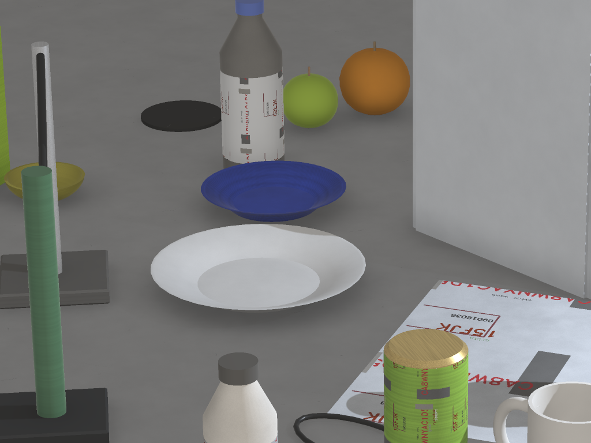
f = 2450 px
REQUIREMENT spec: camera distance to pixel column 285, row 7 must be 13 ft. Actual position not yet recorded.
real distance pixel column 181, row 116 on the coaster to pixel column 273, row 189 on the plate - 0.8 ft
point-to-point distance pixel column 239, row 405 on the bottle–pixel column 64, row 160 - 2.8 ft
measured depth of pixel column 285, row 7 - 10.2 ft
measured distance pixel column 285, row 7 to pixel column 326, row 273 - 2.8 ft
